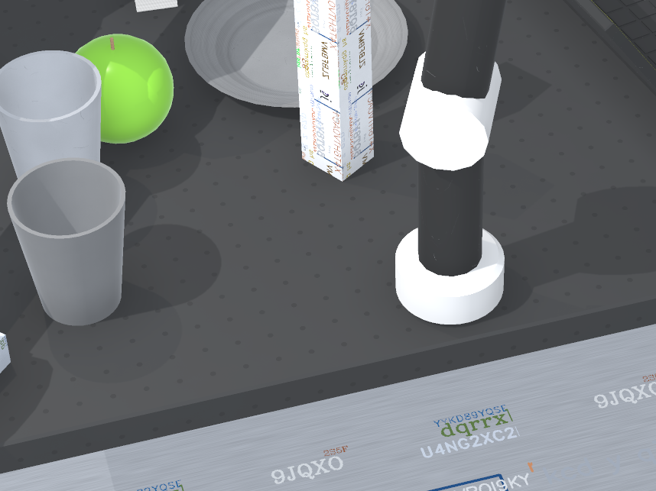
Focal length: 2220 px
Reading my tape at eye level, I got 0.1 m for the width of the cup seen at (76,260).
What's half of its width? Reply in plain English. That would be 0.05 m.
